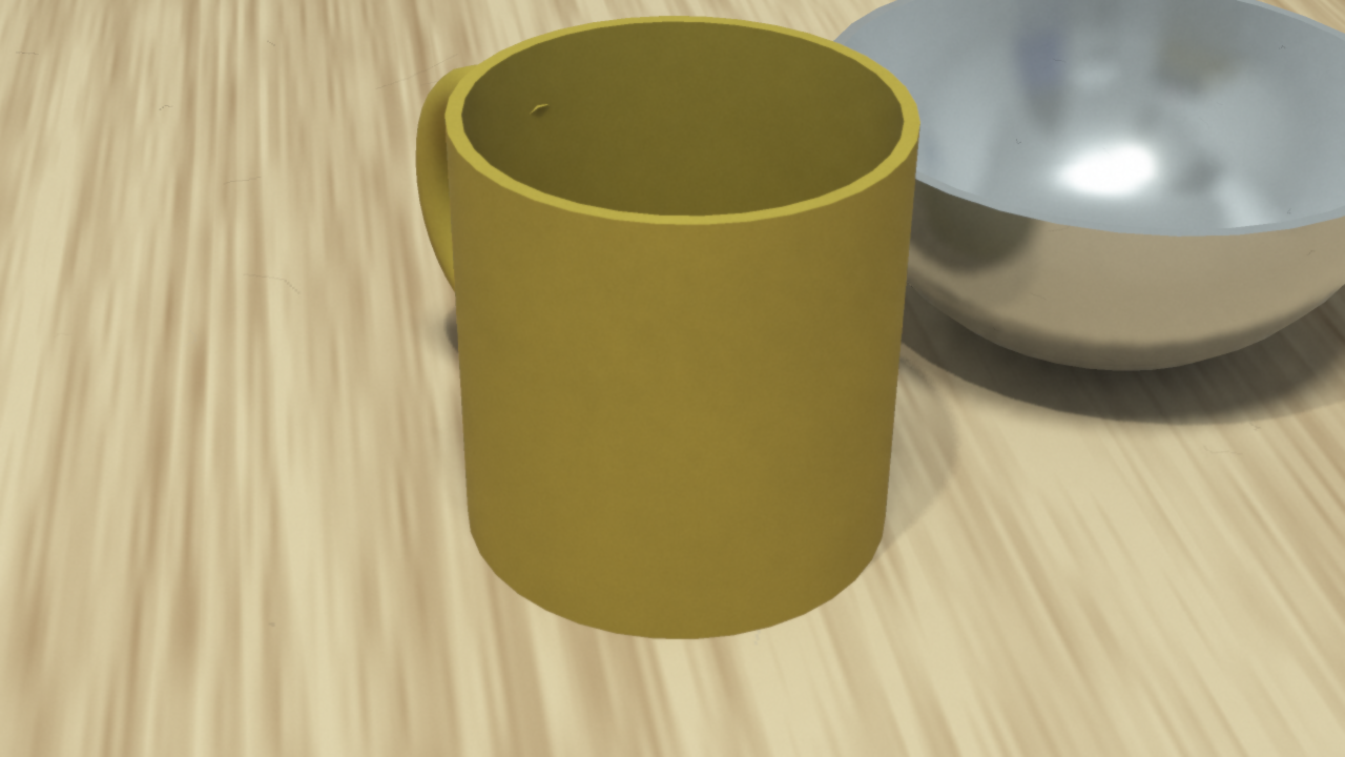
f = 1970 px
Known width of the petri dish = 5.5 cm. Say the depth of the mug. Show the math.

Real span ≈ 8.4 cm
Edges: (456, 307), (900, 346)
Span in pixels = √((900 - 456)² + (346 - 307)²) = 446 px
Depth = focal length · real span / span in pixels = 1970 · 8.4 / 446 = 37.1 cm
